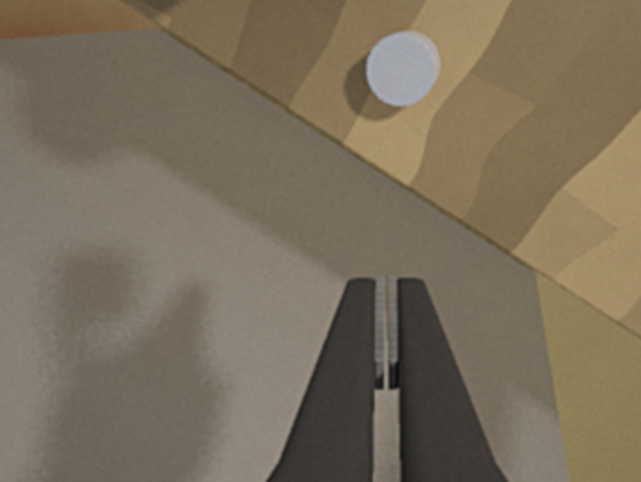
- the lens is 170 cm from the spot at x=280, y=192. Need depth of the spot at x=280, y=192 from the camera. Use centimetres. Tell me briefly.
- According to the information above, 170 centimeters.
